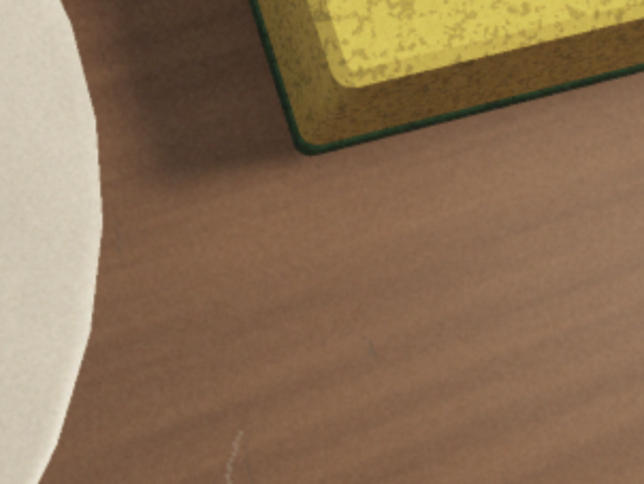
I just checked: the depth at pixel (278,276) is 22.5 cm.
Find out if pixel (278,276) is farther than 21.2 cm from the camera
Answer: yep
